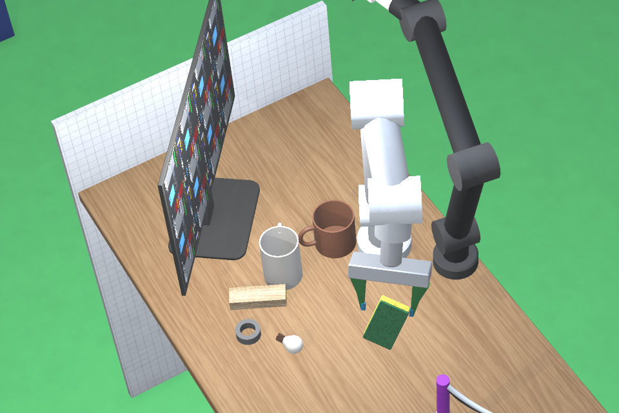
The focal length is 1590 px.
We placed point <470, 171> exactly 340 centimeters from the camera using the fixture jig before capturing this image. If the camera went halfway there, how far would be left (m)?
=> It works out to 1.7 meters.
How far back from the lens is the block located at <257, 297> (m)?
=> The block located at <257, 297> is at a depth of 3.79 meters.
